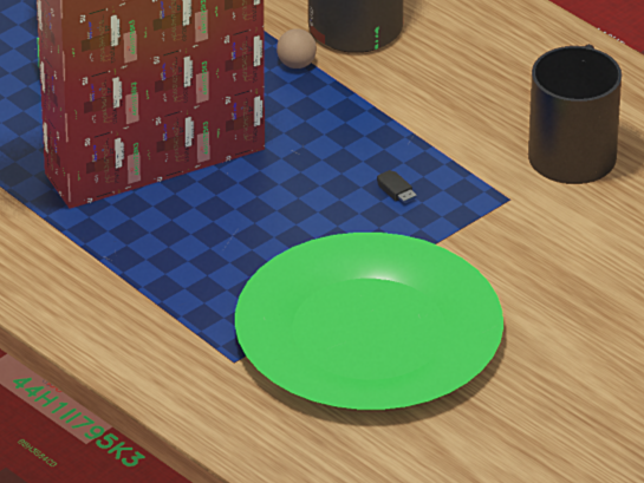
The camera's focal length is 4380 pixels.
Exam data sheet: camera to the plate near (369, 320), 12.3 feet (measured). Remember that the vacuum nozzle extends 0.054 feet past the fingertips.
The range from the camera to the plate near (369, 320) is 12.3 feet.
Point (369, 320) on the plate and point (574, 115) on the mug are 0.9 feet apart.
